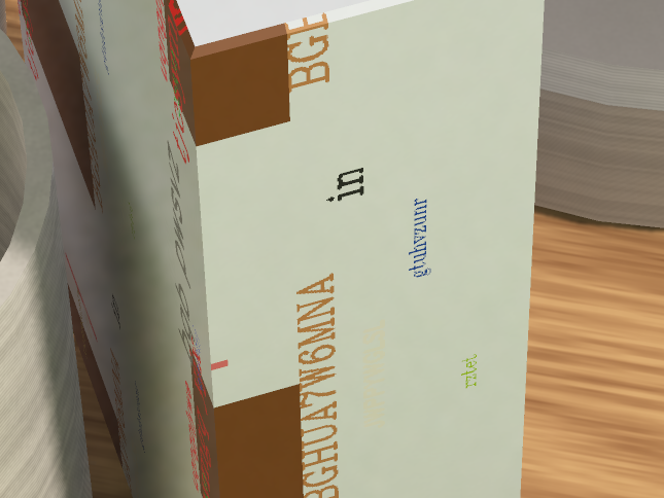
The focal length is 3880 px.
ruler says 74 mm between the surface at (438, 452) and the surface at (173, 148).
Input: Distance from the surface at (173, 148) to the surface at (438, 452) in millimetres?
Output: It's 74 mm.
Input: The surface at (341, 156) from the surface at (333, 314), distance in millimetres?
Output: It comes to 32 mm.
